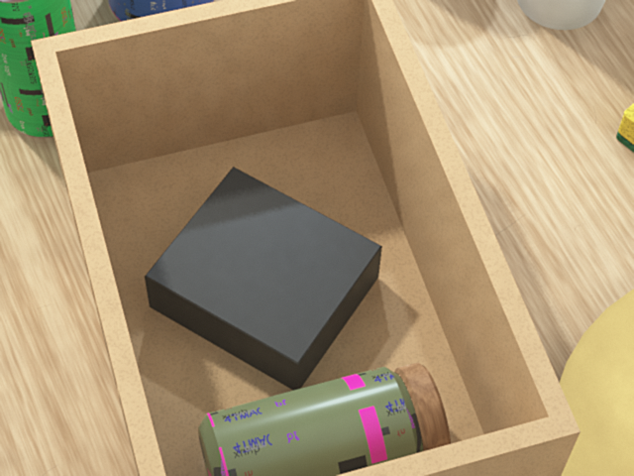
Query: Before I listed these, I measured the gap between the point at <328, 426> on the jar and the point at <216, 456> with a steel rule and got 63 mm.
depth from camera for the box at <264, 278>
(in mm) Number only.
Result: 836
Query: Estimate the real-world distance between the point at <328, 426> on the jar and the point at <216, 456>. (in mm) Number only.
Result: 63
